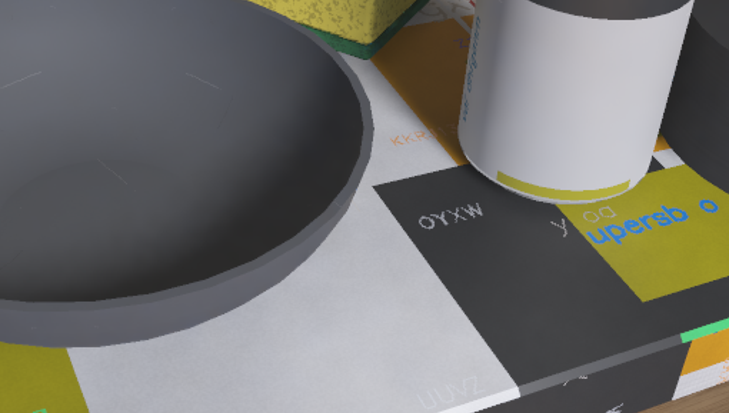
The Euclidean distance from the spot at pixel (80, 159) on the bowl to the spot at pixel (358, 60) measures 11.6cm.
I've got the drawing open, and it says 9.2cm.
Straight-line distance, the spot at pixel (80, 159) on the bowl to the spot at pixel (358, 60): 9.2cm.
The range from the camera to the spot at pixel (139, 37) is 31cm.
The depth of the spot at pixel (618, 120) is 28.2cm.
